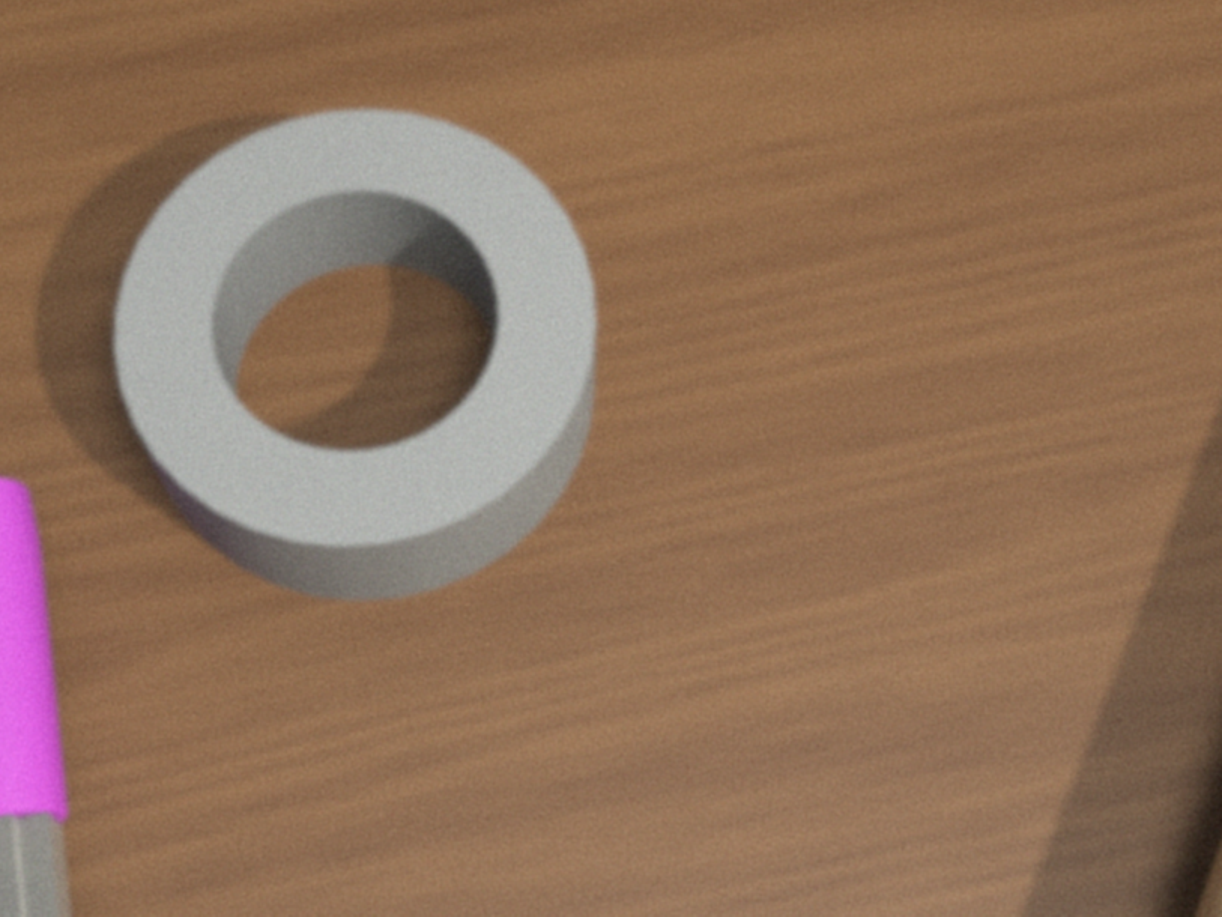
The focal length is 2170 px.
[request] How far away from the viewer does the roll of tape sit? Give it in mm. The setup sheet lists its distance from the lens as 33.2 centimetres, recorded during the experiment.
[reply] 332
